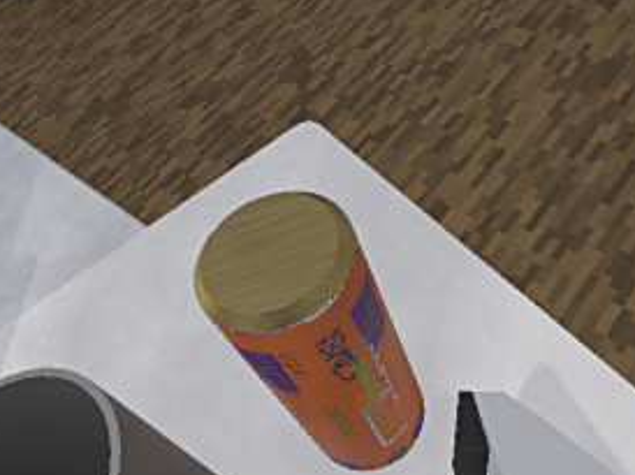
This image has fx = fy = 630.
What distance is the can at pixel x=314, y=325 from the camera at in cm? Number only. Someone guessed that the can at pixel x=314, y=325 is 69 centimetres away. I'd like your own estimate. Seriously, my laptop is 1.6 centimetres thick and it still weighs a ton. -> 18
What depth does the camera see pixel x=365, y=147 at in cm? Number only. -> 163
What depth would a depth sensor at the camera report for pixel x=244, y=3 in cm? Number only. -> 226
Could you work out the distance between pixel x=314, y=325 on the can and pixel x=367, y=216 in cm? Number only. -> 19
